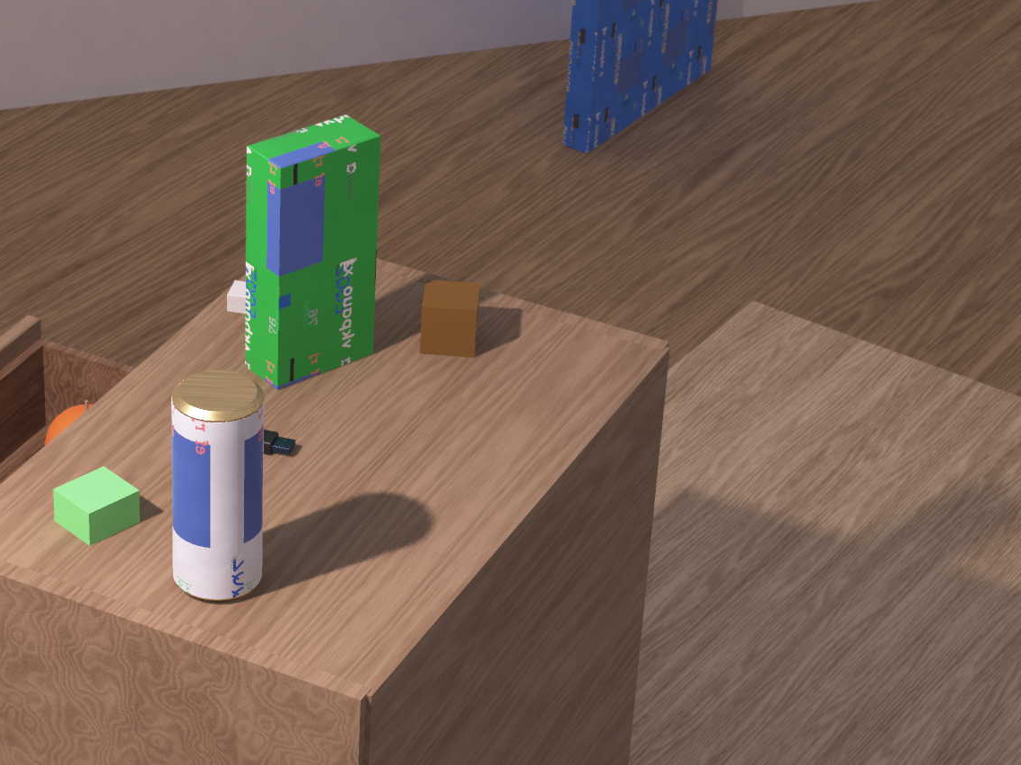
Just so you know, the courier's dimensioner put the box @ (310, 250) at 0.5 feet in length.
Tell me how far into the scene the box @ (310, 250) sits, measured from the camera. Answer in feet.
Approx. 5.4 feet
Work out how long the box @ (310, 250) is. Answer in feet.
0.5 feet
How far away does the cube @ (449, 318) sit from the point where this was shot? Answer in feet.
Approx. 5.6 feet
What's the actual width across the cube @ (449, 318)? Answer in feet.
Approx. 0.1 feet
